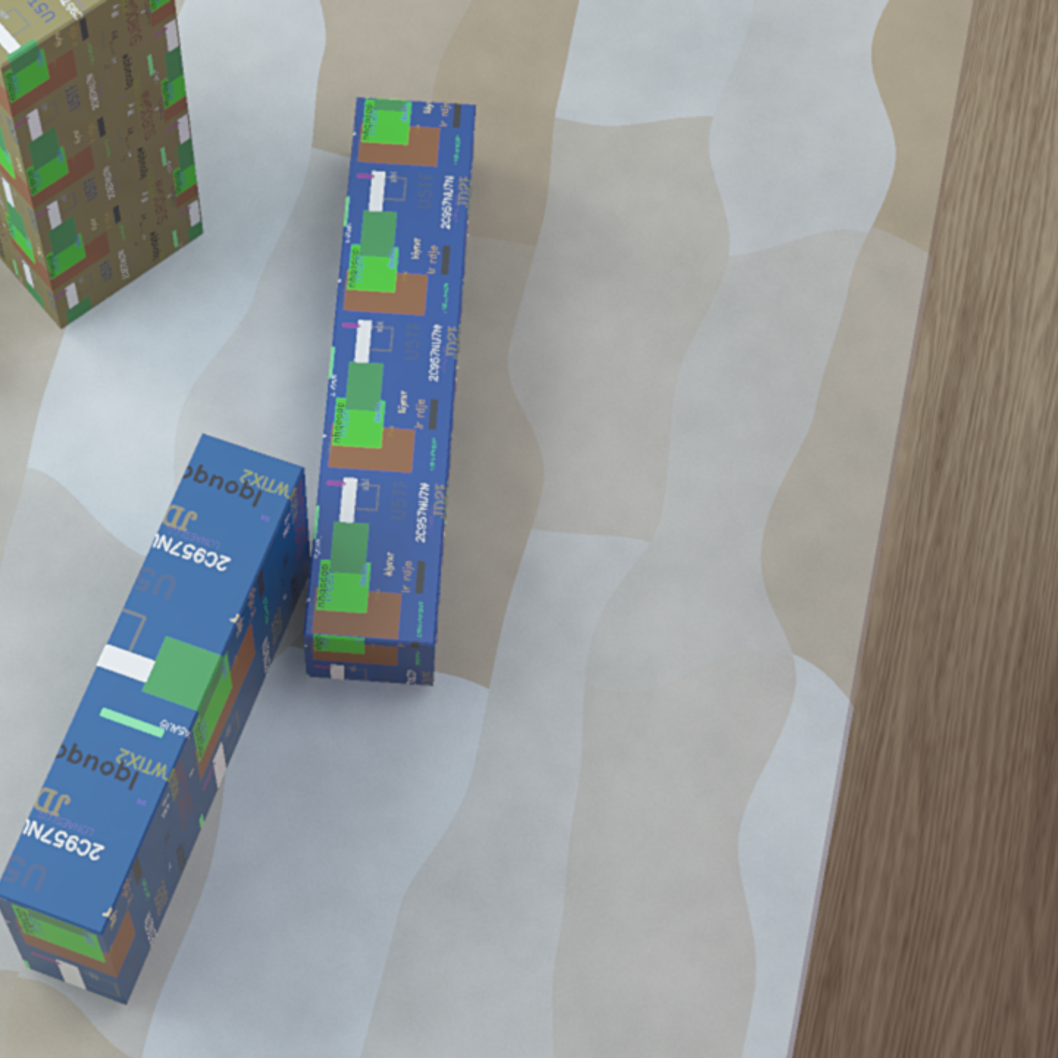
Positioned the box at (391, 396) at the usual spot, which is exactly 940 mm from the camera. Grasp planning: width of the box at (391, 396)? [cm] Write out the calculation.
Distance from the camera = 94.0 cm (as stated)
Endpoints: (328, 385), (454, 395)
Size in pixels = sqrt((454 - 328)^2 + (395 - 385)^2) = 126 px
Focal length ≈ 2670 px
Actual size = distance from the camera * size in pixels / focal length = 94.0 * 126 / 2670 = 4.4 cm
